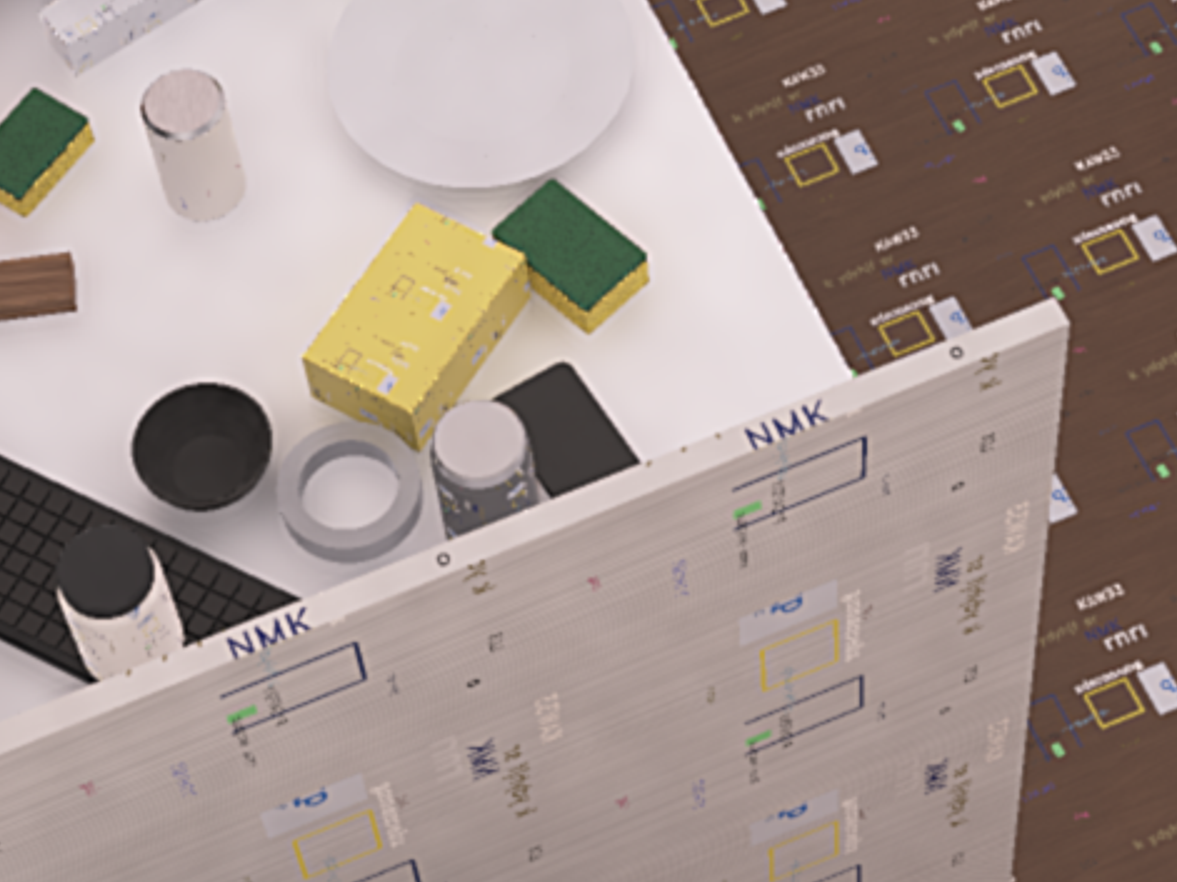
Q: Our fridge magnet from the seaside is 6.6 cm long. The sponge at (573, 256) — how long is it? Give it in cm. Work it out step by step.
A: Distance from the camera ~ 277.3 cm
Edges: (523, 205), (622, 304)
Size in the image = sqrt((622 - 523)**2 + (304 - 205)**2) = 140 px
Focal length ~ 3620 px
Actual size = distance from the camera * size in the image / focal length = 277.3 * 140 / 3620 = 10.7 cm
